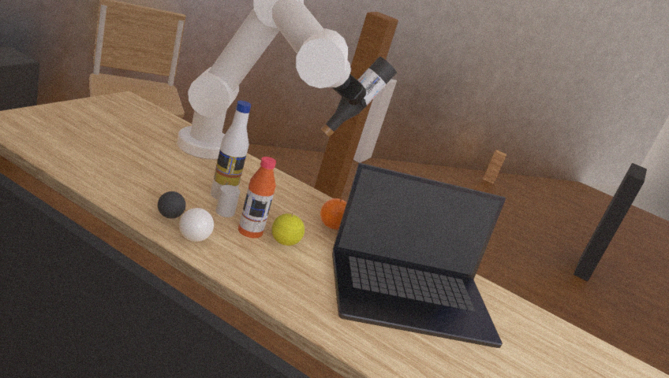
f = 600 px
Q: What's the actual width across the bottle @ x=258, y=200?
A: Approximately 53 mm.
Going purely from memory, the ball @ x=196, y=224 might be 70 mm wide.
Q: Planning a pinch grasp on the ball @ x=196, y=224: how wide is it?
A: I'd estimate 64 mm.
